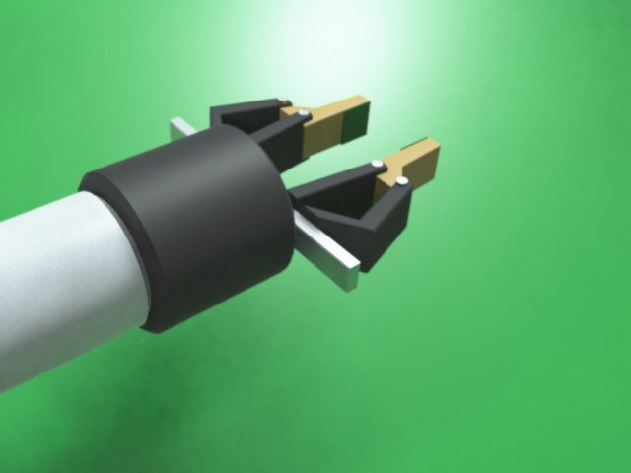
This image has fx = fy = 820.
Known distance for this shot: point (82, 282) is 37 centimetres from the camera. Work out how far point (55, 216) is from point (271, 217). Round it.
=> 11 centimetres.
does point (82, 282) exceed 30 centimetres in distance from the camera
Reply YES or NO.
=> YES.
